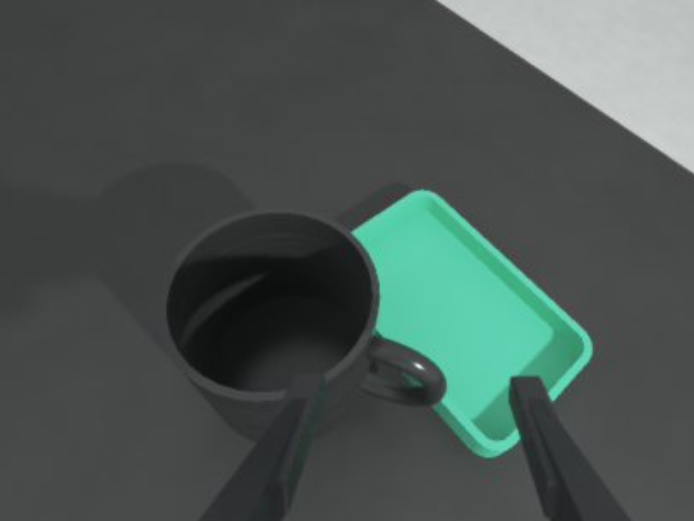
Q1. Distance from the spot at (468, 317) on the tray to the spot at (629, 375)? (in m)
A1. roughly 0.099 meters

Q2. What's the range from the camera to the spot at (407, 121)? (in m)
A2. roughly 0.358 meters

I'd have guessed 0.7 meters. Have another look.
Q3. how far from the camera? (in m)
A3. roughly 0.358 meters

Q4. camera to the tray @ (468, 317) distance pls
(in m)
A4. roughly 0.276 meters

